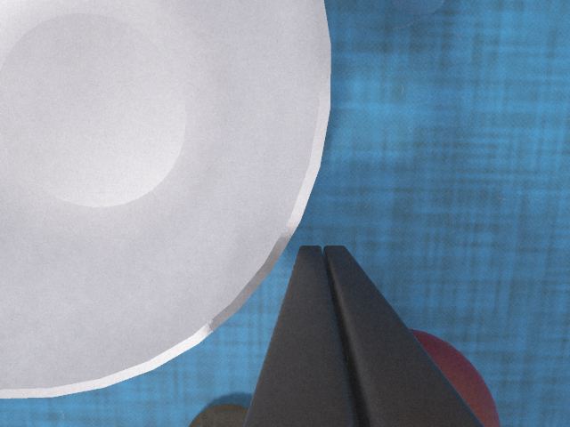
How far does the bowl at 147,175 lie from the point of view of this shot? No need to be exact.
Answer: 0.13 m
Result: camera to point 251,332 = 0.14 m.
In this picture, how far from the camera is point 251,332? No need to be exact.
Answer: 0.14 m
